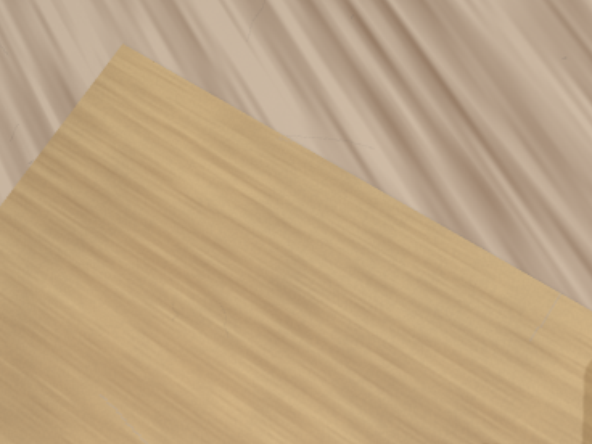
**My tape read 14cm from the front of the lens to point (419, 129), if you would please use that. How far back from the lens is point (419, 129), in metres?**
0.14 m

